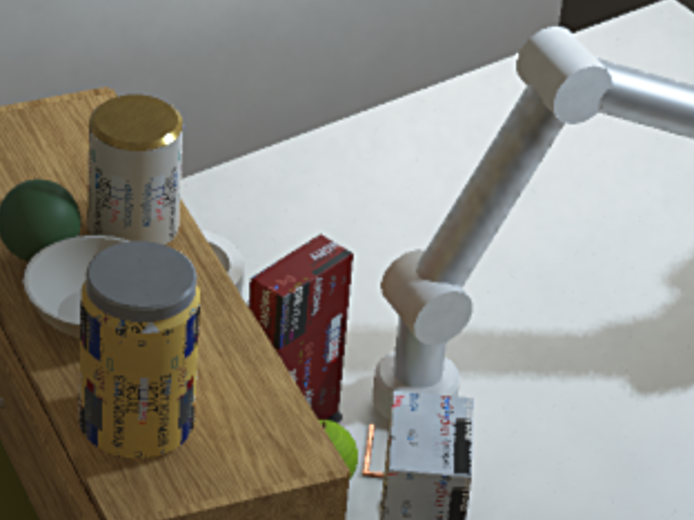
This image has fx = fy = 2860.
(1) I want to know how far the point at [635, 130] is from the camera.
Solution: It's 9.3 feet away.
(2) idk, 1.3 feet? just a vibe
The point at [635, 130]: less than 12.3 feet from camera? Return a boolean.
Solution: True
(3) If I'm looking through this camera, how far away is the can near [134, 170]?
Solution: Estimated at 7.3 feet.
